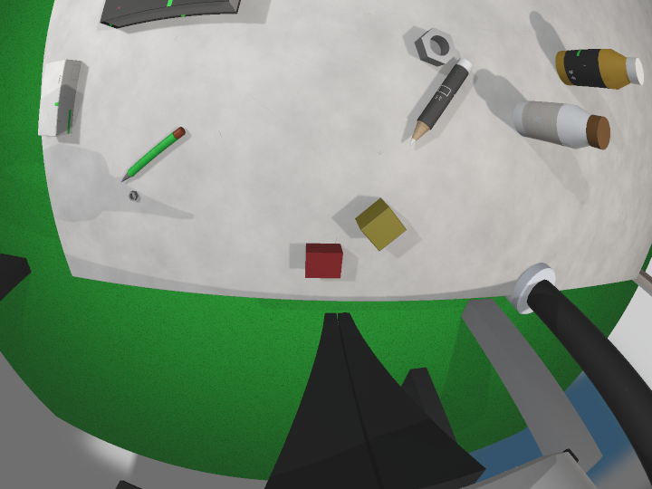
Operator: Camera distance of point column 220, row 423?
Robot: 1622 mm.
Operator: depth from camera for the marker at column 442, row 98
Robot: 194 mm.
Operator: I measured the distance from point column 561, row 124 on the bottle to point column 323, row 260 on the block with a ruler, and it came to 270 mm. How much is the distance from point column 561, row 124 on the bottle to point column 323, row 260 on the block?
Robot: 270 mm.
